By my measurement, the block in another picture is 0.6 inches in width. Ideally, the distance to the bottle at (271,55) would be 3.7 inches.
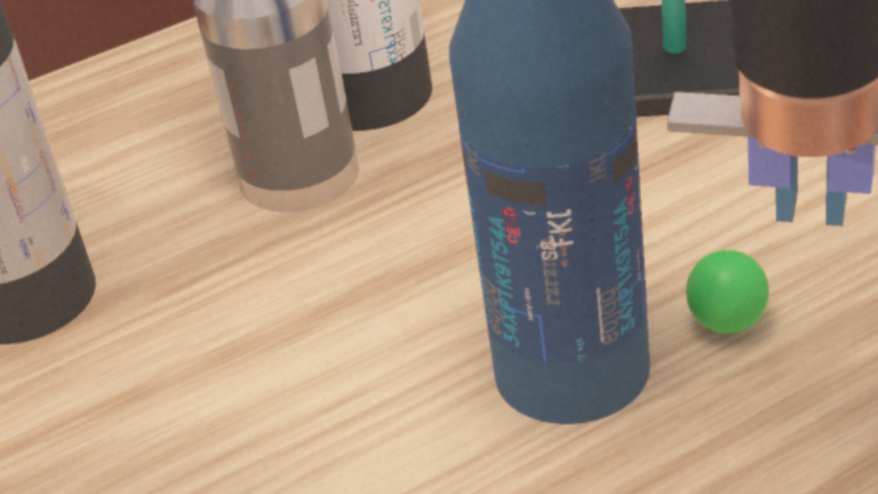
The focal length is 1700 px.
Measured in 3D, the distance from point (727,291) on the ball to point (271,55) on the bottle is 10.4 inches.
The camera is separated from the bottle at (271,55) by 34.2 inches.
